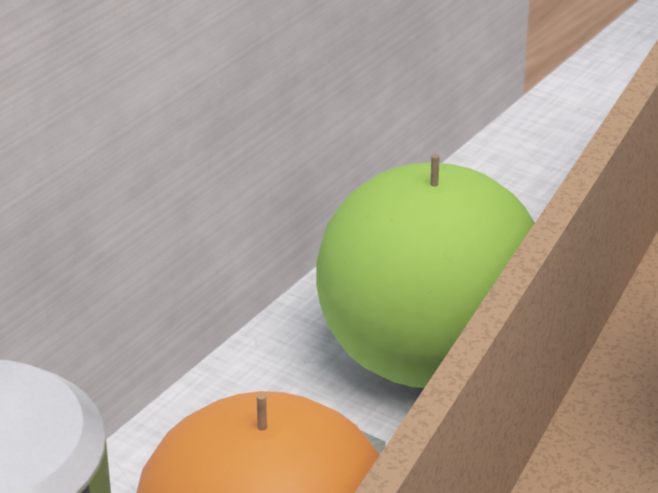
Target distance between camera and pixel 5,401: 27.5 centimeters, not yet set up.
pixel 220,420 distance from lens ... 46.7 centimeters
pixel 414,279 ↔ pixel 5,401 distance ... 19.9 centimeters
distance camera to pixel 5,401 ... 36.1 centimeters
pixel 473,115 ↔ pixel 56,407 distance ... 82.3 centimeters
